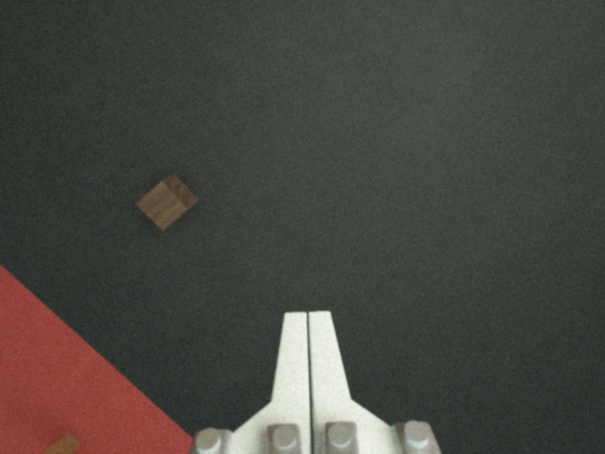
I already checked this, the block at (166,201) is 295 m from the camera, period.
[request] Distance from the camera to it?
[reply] That 295 m doesn't fit this picture. I'd estimate 295 mm.
